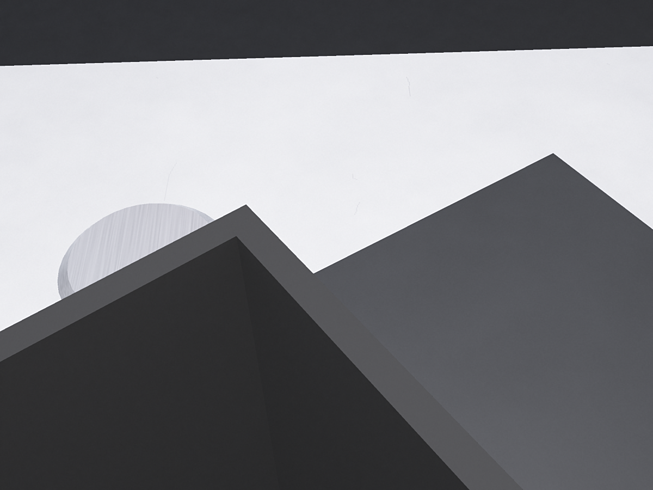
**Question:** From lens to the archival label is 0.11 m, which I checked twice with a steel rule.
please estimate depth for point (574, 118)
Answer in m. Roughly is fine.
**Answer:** 0.48 m

